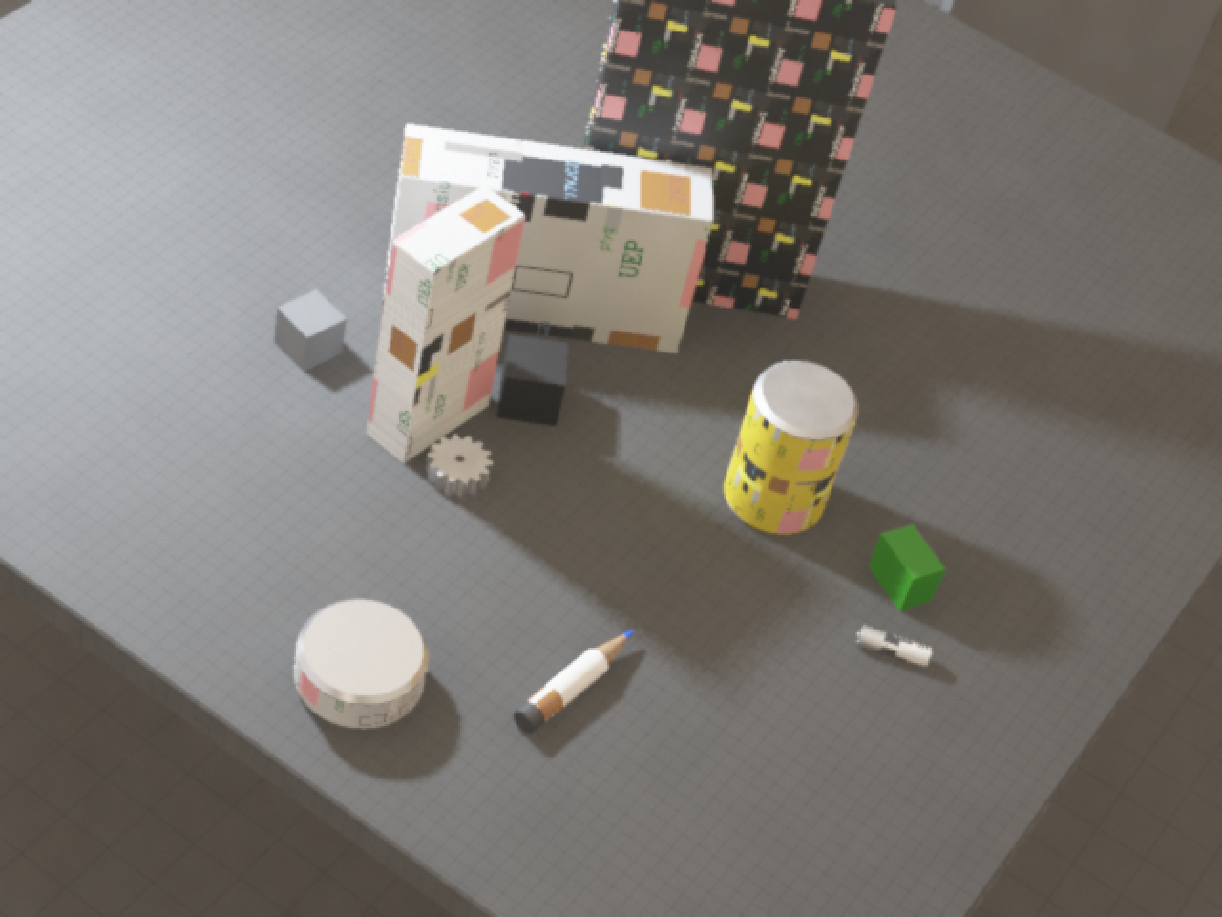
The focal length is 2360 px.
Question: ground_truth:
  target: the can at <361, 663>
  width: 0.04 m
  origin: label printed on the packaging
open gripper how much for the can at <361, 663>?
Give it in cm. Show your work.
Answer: Real span ≈ 4.0 cm (from the question)
There's nothing to calculate: the width is 4.0 cm.
